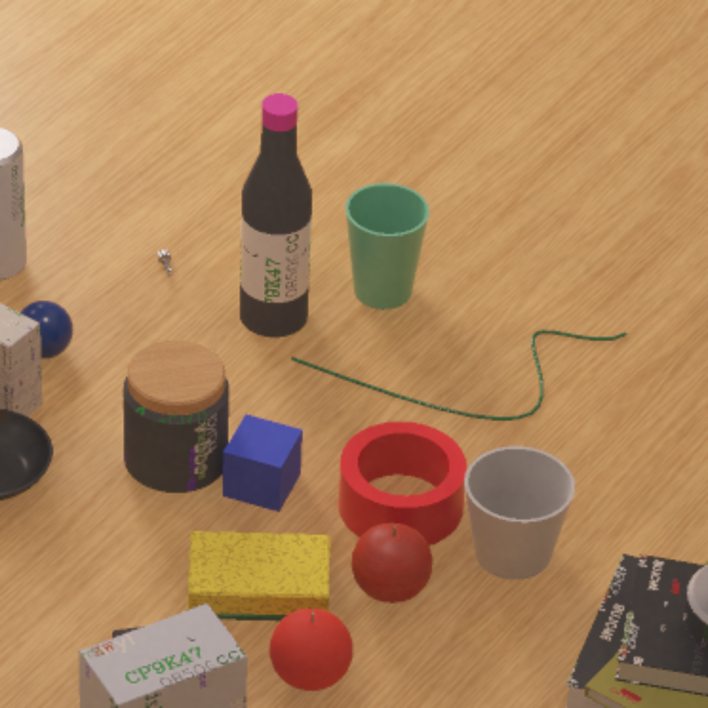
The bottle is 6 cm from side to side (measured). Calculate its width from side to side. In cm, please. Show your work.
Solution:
Actual size: about 6.0 cm (from the question)
Answer: 6.0 cm
